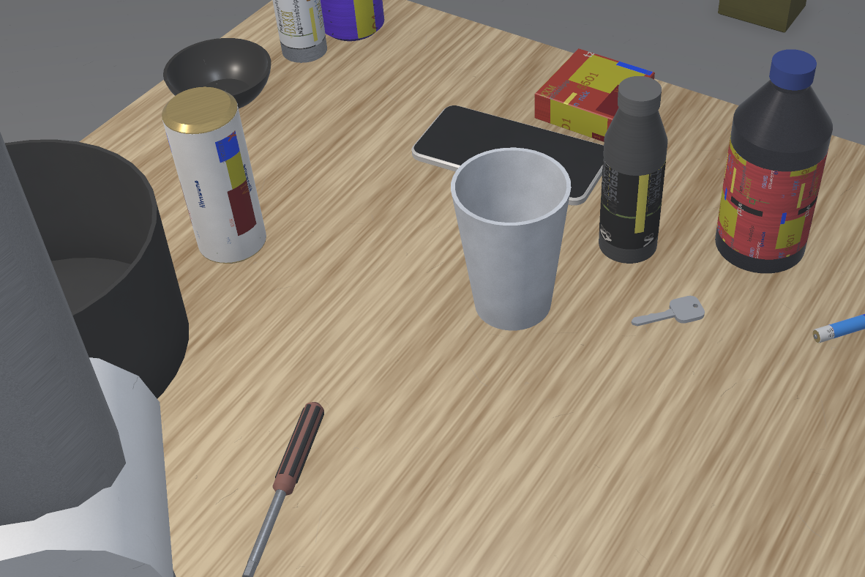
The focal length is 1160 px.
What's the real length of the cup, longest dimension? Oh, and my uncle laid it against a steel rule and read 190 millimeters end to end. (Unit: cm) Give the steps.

Physical span = 19.0 cm, as given
So the length is 19.0 cm.
